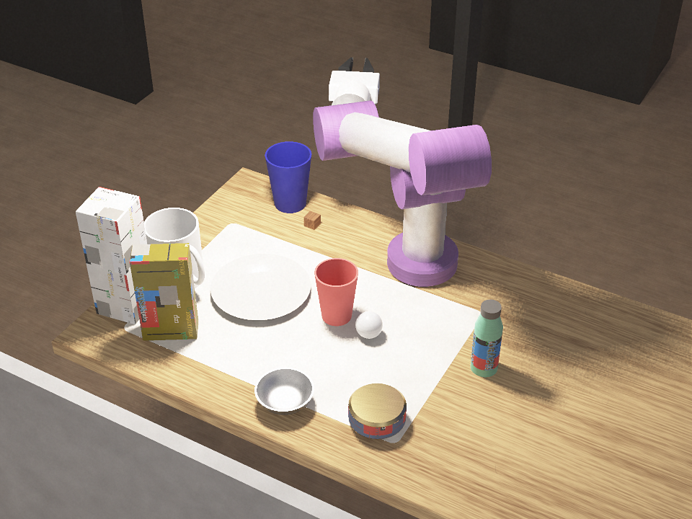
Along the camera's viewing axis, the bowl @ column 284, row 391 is 1.6 m out.
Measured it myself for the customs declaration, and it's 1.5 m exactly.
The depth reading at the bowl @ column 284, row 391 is 1.5 m.
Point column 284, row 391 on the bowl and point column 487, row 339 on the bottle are 0.3 m apart.
